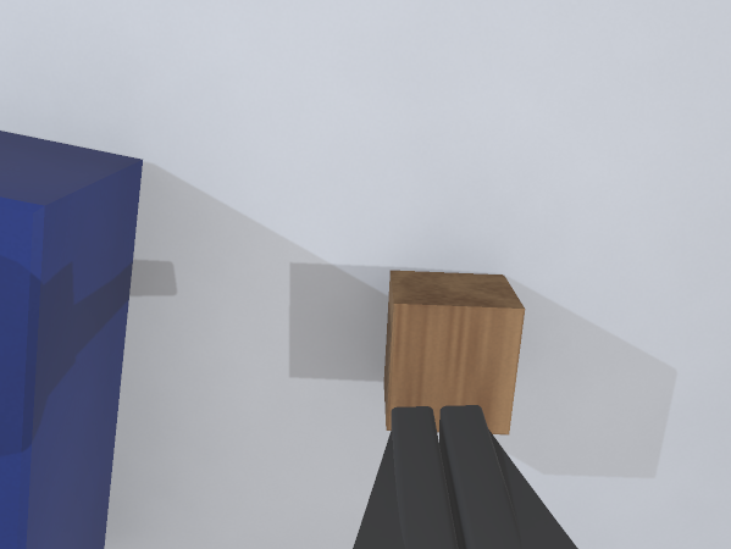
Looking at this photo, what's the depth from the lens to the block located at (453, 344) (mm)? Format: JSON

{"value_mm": 150}

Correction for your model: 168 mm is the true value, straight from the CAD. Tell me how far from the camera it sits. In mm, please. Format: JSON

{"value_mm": 168}

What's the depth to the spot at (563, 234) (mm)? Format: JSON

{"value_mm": 188}

